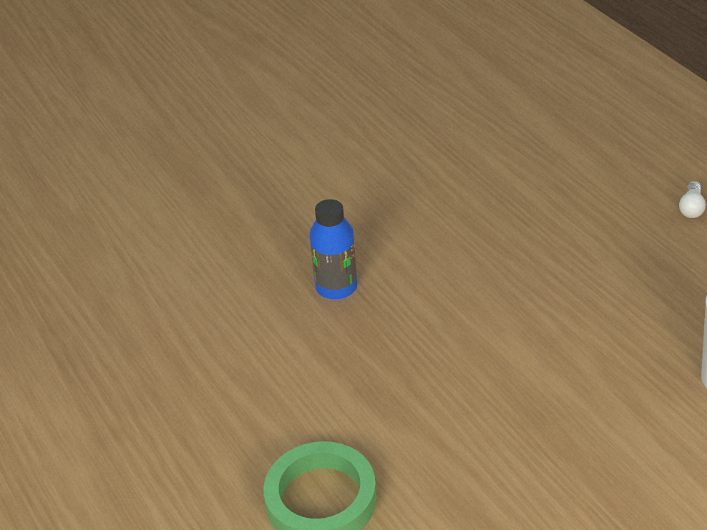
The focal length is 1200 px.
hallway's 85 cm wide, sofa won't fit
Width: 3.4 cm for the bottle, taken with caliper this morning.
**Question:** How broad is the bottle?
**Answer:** 3.4 cm

